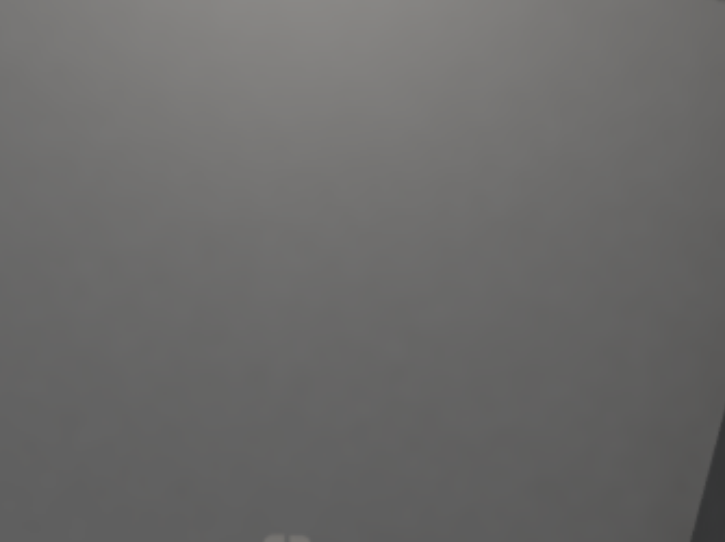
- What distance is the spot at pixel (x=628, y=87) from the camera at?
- 5.2 in
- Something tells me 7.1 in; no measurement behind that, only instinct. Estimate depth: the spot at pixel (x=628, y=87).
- 5.2 in
